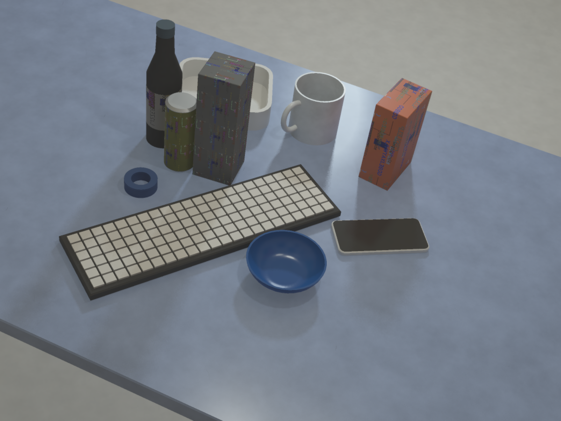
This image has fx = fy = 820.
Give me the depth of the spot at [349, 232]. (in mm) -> 1331 millimeters
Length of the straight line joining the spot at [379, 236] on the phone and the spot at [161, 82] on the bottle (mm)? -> 436 millimeters
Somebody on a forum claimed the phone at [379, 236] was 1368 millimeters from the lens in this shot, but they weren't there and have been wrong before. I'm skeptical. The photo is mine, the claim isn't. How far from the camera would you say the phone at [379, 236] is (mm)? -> 1331 millimeters
